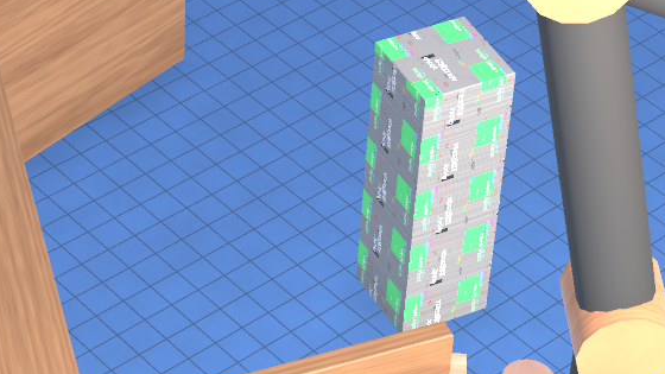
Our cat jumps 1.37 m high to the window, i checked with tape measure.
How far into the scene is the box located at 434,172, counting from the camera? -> I'd say 1.78 m.
